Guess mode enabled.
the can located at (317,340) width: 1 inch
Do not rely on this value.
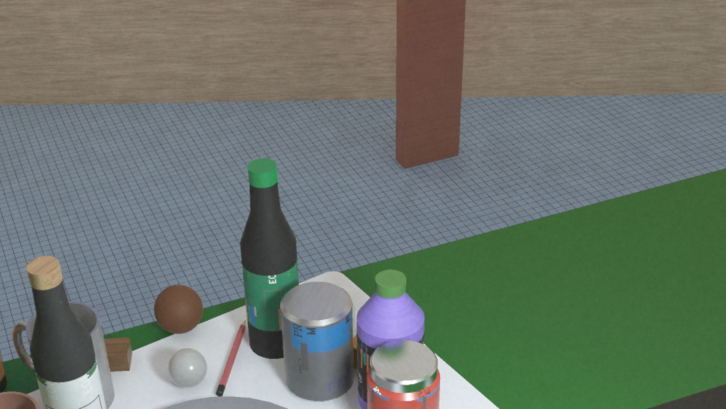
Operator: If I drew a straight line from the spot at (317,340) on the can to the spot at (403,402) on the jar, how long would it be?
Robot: That's roughly 5 inches.
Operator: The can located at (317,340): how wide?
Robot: 2.8 inches, roughly.
